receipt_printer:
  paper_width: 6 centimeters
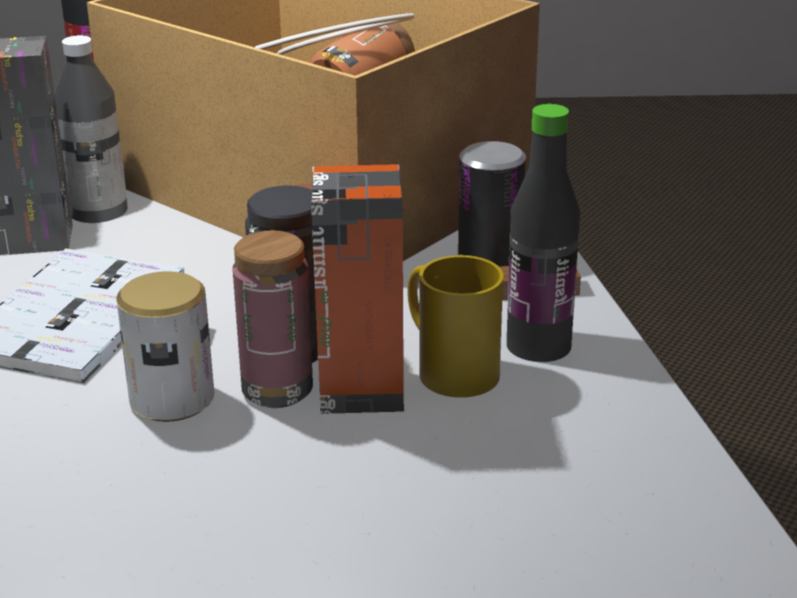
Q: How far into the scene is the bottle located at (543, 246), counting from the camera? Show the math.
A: Real size ≈ 23.5 cm
Edge pixels: (536, 361), (552, 104)
Size in pixels = √((552 - 536)² + (361 - 104)²) = 257 px
Focal length ≈ 1290 px
Distance from the camera = focal length · real size / size in pixels = 1290 · 23.5 / 257 = 118.0 cm
